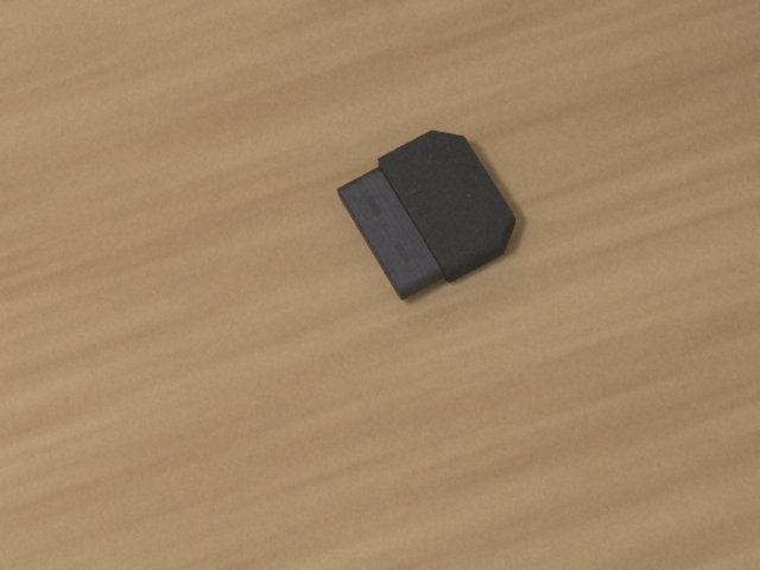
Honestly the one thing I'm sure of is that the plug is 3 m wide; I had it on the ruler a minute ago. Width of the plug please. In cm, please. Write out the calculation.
3 m can't be right, so I'll go by the picture.
Depth ≈ 47.7 cm
Endpoints: (369, 248), (490, 176)
Size in pixels = √((490 - 369)² + (248 - 176)²) = 141 px
Focal length ≈ 2030 px
Actual size = depth × size in pixels / focal length = 47.7 × 141 / 2030 = 3.3 cm
